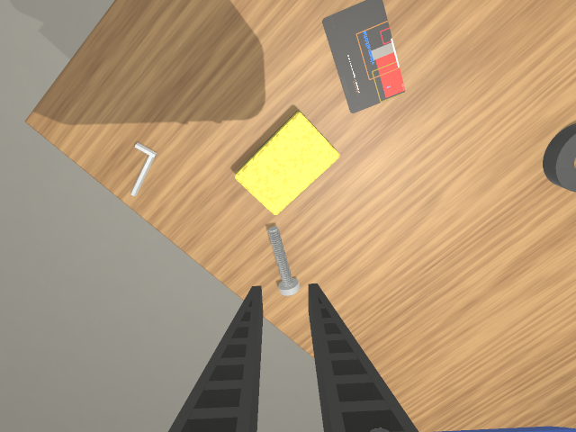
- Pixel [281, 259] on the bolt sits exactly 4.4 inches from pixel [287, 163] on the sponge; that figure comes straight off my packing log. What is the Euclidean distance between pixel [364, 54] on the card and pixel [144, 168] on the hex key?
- about 9.7 inches
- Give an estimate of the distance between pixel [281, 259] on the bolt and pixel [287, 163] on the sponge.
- 4.4 inches
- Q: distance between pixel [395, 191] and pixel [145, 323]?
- about 49.5 inches
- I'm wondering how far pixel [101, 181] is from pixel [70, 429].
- about 66.8 inches
